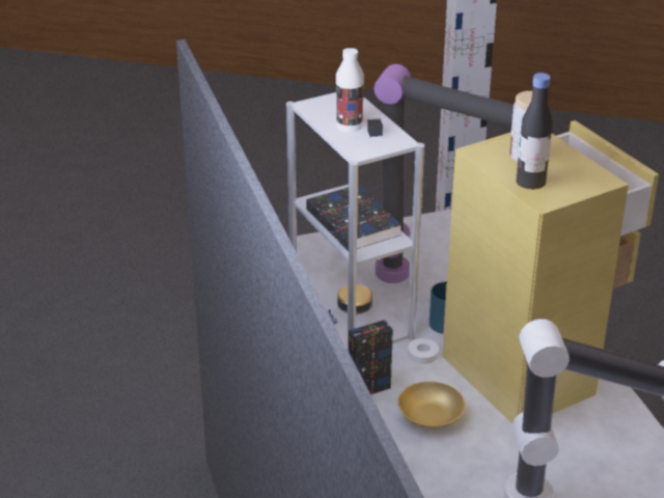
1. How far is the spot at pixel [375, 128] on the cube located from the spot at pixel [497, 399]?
65 centimetres
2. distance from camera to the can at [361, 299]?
306 centimetres
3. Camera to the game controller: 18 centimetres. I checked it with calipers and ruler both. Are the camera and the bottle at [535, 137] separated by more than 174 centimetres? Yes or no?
yes
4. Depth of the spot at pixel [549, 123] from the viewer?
244 centimetres
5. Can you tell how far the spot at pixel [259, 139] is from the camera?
529 centimetres
